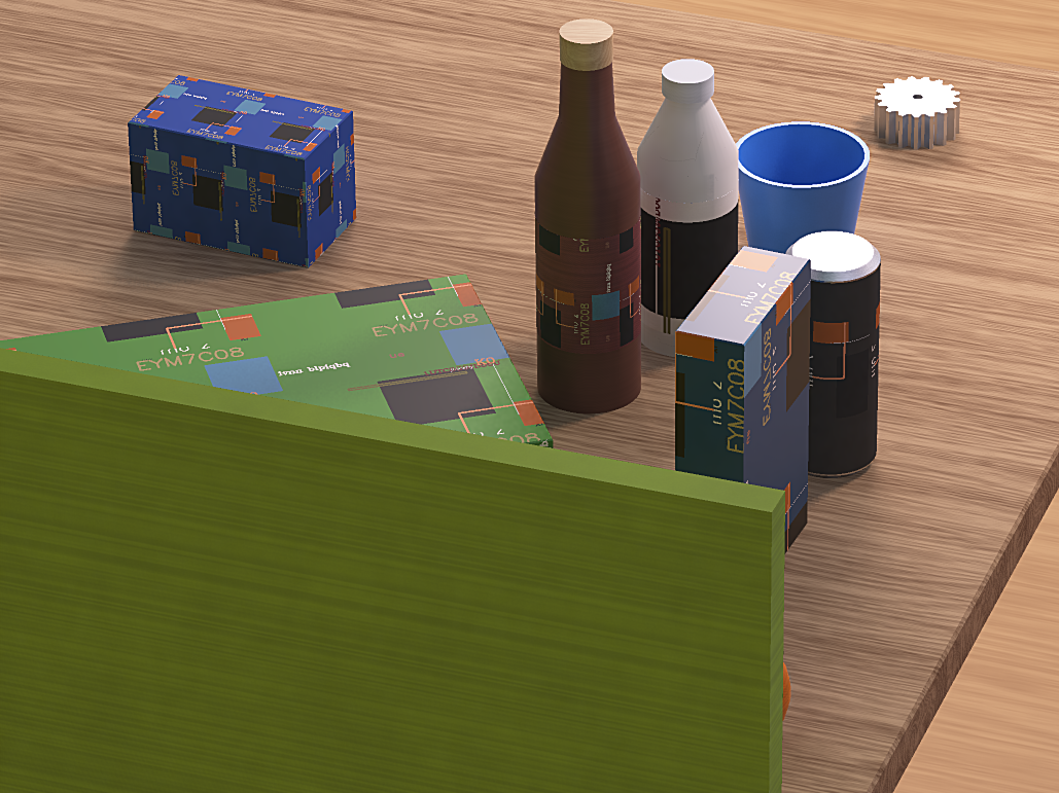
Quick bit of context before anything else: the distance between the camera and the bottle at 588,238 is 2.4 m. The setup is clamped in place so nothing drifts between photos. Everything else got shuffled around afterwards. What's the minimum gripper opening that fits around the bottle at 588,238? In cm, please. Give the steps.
Depth = 240.0 cm (as stated)
Opposite edges: (536, 216), (641, 215)
Apparent span = sqrt((641 - 536)**2 + (216 - 215)**2) = 105 px
Focal length ~ 5820 px
Real span = depth * apparent span / focal length = 240.0 * 105 / 5820 = 4.3 cm
